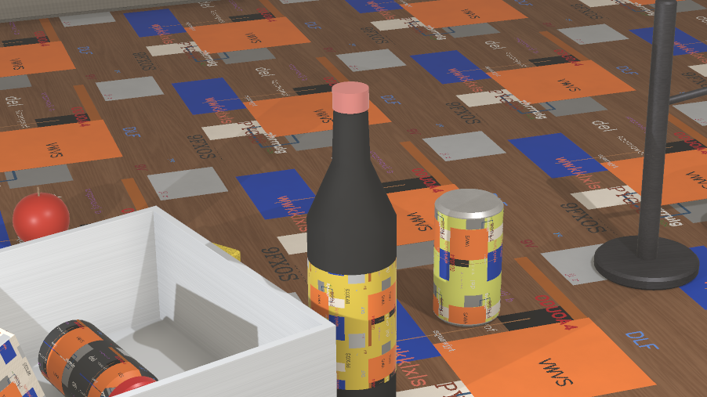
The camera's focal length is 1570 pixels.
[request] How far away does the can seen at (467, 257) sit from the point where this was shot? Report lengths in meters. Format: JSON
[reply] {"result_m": 1.49}
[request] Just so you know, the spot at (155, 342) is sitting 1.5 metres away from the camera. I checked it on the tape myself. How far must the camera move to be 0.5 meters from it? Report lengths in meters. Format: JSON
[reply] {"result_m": 1}
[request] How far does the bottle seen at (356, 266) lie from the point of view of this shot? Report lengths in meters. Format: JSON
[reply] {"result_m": 1.3}
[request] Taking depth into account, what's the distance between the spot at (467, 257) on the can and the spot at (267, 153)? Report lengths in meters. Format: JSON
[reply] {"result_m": 0.51}
